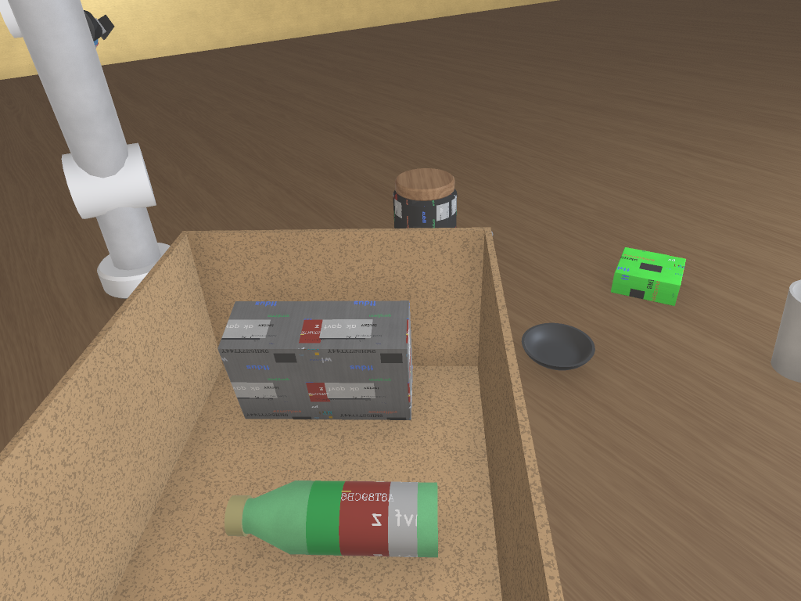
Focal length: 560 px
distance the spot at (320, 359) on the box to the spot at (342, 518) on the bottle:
14.2 cm.
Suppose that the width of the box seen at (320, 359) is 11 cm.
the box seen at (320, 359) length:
15.7 cm.
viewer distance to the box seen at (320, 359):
45.8 cm.
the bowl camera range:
59.1 cm.
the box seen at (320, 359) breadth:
11 cm.
